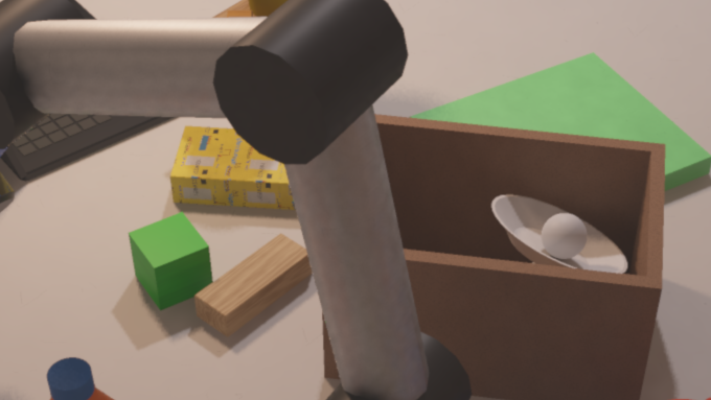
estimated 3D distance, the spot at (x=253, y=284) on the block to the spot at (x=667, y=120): 53.1 centimetres
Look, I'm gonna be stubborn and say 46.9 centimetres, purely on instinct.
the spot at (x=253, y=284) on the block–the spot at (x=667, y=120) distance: 53.1 centimetres
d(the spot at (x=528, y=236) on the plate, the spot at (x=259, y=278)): 27.5 centimetres
